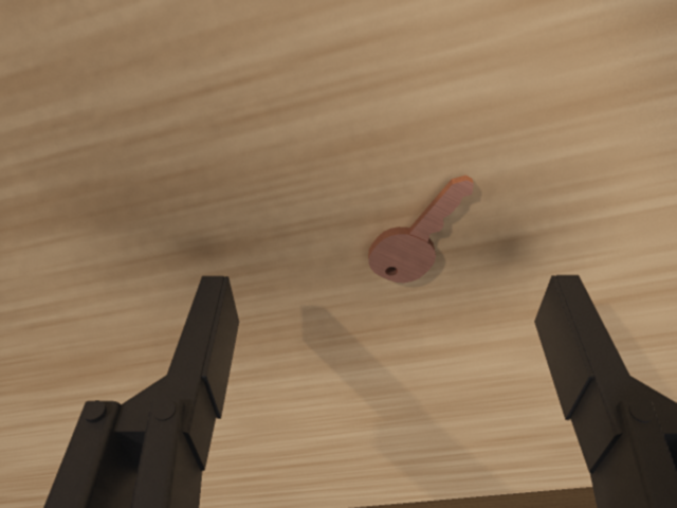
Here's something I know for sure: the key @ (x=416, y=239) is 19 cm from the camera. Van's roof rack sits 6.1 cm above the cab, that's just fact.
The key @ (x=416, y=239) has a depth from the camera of 19 cm.
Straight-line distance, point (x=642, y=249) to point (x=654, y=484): 10.1 cm.
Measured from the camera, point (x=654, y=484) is 12 cm away.
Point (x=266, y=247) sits 20 cm from the camera.
